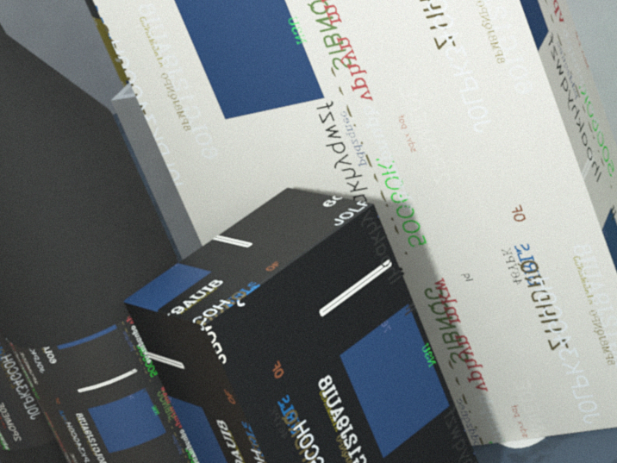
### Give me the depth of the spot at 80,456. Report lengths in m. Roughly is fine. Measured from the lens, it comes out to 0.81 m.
0.81 m.

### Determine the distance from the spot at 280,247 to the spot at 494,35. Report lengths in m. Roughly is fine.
Approximately 0.11 m.

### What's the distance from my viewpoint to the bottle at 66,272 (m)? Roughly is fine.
Approximately 0.77 m.

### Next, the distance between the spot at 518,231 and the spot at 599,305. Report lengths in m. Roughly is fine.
Approximately 0.04 m.

